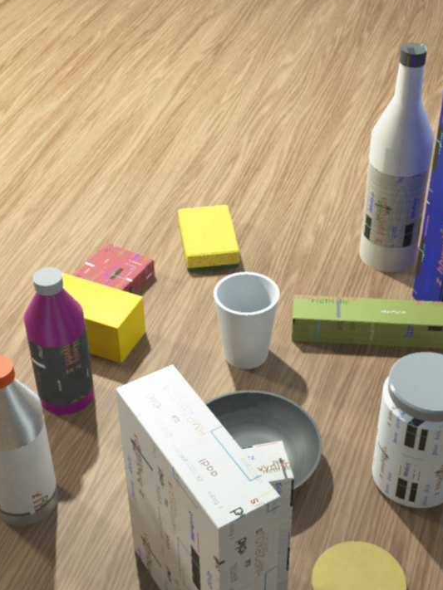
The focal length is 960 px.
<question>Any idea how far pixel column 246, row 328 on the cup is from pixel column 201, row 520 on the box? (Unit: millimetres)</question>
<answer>381</answer>
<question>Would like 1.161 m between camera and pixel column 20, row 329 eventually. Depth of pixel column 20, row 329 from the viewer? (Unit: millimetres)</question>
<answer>1181</answer>
